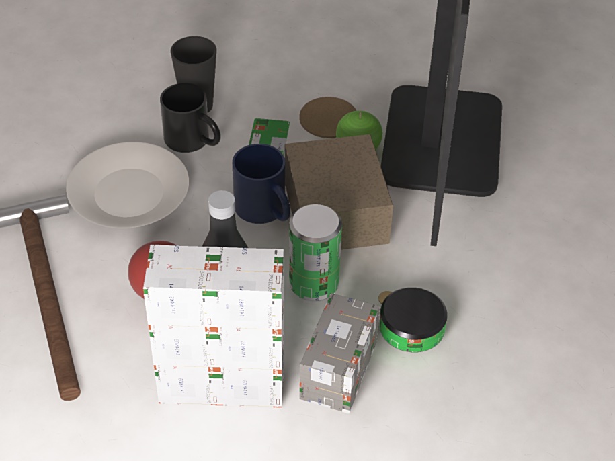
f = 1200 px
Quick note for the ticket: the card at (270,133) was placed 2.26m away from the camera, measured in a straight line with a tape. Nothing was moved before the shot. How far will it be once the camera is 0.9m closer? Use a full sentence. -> Going by the figure you gave, it's 1.36m.
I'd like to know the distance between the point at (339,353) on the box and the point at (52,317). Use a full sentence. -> From the point at (339,353) on the box to the point at (52,317) it is 0.47m.
